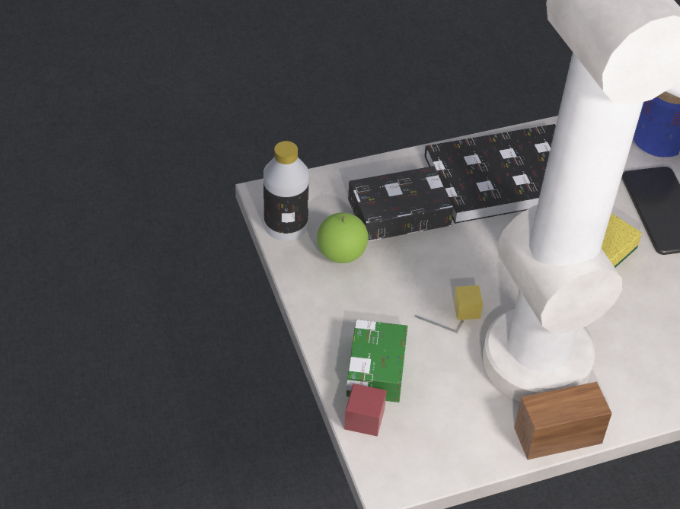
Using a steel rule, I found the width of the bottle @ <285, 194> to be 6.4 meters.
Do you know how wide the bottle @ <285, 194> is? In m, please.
Roughly 0.06 meters. The 6.4 meters figure must have the wrong number or unit.

